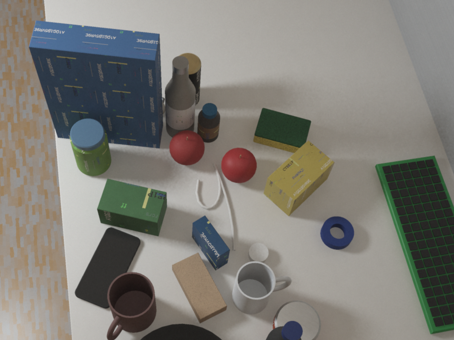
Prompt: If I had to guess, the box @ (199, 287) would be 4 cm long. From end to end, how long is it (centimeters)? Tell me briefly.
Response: 12 cm.

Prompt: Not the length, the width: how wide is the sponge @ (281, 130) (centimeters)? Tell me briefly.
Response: Somewhere near 11 cm.

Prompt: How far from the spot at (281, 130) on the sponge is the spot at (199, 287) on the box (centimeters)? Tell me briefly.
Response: Approximately 38 cm.

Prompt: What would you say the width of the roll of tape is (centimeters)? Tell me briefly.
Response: Around 6 cm, I'd say.

